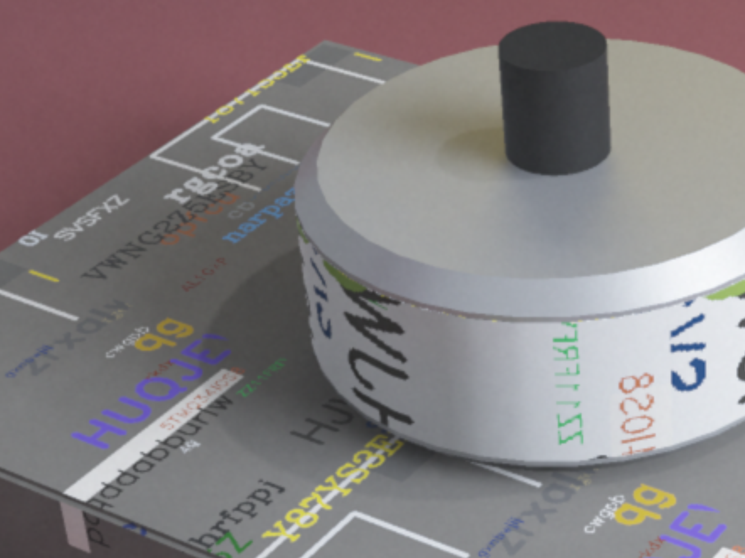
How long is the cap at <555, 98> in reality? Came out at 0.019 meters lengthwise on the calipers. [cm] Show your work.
Actual span = 1.9 cm (as stated)
No estimate is needed, so the answer is 1.9 cm.
